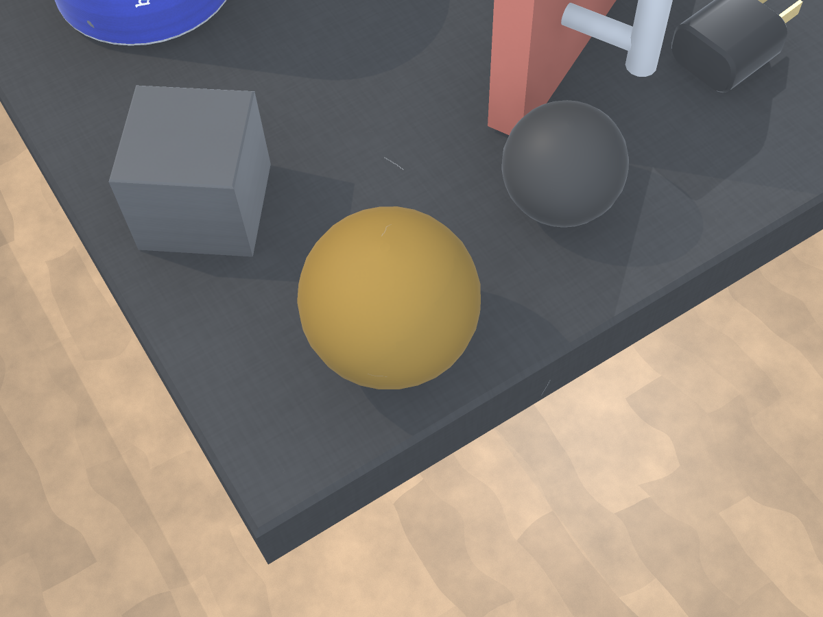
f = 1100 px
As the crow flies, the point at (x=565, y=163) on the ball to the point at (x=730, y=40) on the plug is 10 cm.
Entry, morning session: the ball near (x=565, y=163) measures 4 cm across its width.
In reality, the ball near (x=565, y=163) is 4 cm wide.
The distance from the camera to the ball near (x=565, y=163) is 34 cm.
